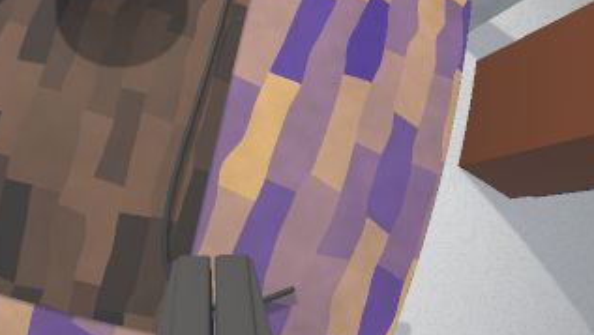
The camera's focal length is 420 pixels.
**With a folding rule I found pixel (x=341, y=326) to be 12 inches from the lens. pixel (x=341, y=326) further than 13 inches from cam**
No.

